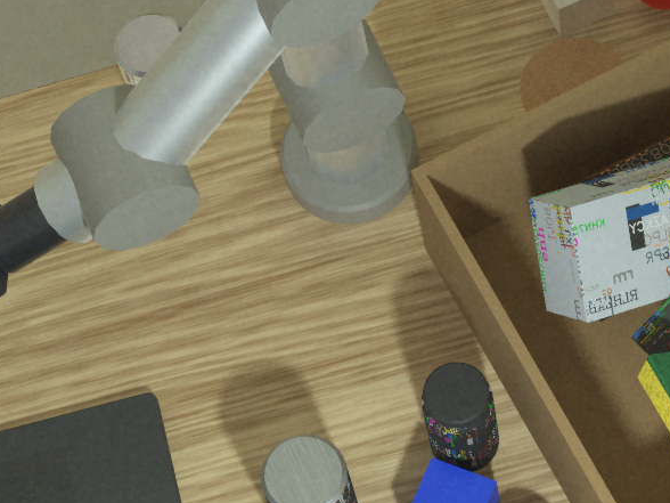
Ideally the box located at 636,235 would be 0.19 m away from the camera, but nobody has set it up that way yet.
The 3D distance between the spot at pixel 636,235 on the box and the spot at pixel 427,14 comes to 0.4 m.
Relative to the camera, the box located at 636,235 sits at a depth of 2.38 m.
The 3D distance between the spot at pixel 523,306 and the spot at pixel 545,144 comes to 0.16 m.
